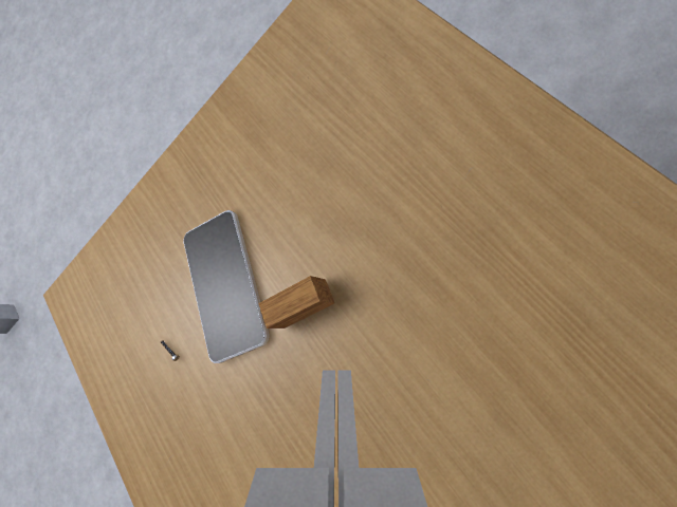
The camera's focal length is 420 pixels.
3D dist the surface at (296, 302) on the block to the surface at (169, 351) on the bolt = 18.3cm.
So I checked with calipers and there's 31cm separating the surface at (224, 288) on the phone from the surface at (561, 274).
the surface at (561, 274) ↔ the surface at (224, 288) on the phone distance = 31cm.
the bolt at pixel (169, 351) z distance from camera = 45.8cm.
